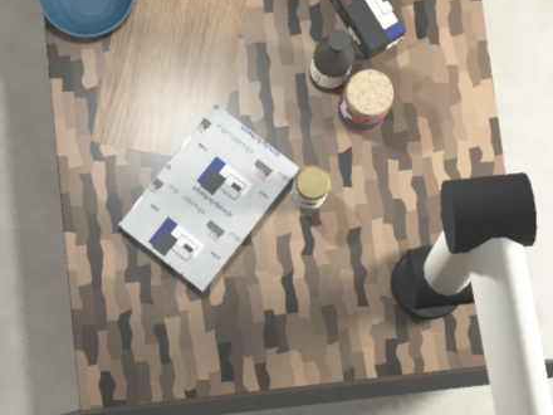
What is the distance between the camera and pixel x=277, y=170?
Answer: Pixel x=277, y=170 has a depth from the camera of 212 cm.
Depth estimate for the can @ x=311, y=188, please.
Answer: The range from the camera to the can @ x=311, y=188 is 201 cm.
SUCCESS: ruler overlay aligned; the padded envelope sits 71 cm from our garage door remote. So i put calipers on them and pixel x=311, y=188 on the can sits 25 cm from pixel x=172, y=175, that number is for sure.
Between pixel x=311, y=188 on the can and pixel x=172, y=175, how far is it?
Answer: The Euclidean distance from pixel x=311, y=188 on the can to pixel x=172, y=175 measures 25 cm.
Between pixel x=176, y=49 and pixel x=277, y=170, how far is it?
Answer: Pixel x=277, y=170 and pixel x=176, y=49 are 27 cm apart.
